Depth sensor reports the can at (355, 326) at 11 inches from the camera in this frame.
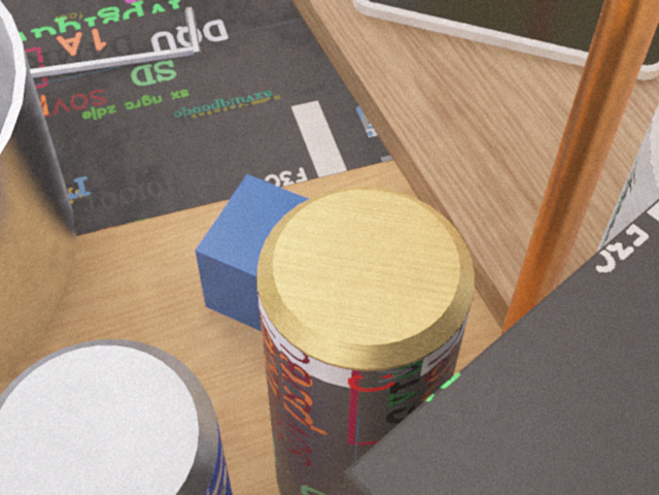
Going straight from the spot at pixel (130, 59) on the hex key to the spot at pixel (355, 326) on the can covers 14 inches.
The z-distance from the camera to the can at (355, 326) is 11 inches.
